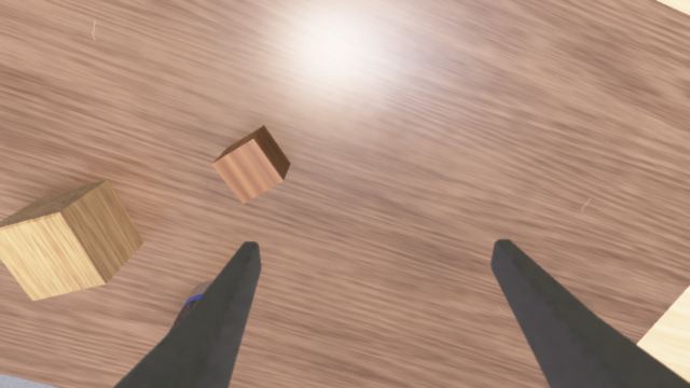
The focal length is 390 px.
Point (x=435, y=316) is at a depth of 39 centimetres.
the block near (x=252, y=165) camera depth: 28 centimetres.
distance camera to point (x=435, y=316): 39 centimetres.
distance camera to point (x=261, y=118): 31 centimetres.
